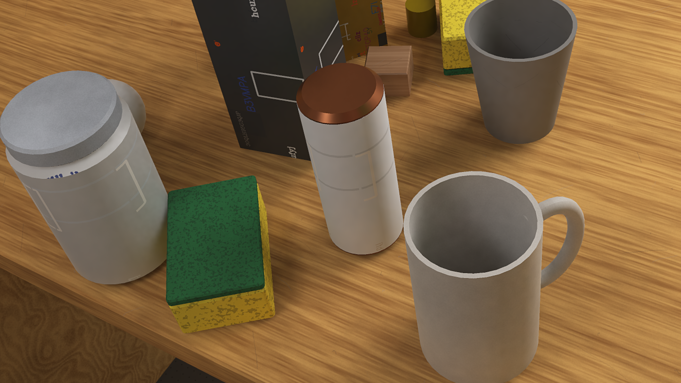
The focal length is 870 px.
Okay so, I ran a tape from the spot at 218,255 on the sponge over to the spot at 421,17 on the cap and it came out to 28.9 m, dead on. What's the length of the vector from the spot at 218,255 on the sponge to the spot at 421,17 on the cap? Roughly 28.9 centimeters. The 28.9 m figure must have the wrong number or unit.
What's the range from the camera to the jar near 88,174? 53.3 centimeters.
